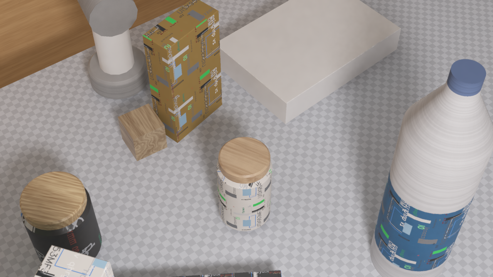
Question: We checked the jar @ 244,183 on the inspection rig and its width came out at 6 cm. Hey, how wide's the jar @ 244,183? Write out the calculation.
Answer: Physical size ≈ 6.0 cm (as stated)
There's nothing to calculate: the width is 6.0 cm.
